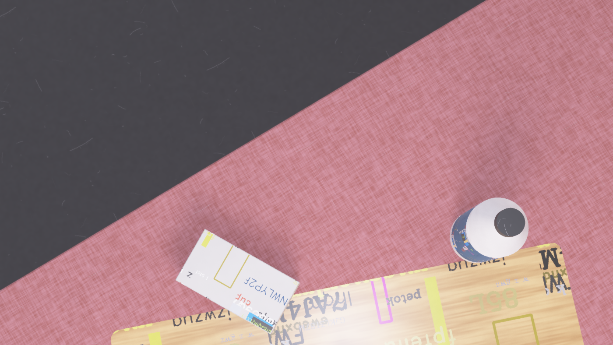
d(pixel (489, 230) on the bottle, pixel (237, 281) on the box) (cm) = 30
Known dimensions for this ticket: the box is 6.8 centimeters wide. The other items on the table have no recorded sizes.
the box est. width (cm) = 6.8
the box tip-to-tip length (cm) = 12.8
